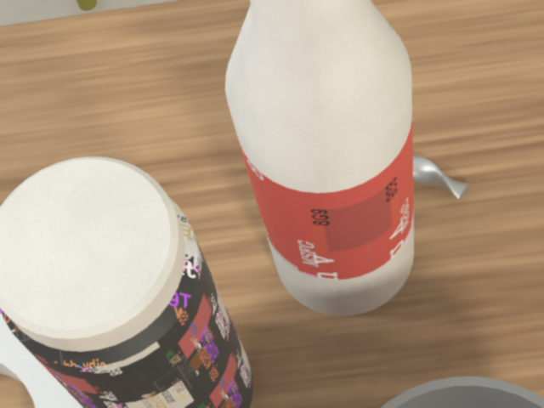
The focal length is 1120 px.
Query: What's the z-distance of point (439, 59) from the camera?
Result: roughly 52 cm
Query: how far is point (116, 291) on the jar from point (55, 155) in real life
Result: roughly 22 cm
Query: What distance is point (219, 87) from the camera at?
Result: roughly 53 cm
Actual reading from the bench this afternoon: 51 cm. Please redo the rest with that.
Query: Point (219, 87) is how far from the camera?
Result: 51 cm
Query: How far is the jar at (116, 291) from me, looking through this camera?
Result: roughly 31 cm
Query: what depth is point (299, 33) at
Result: roughly 30 cm
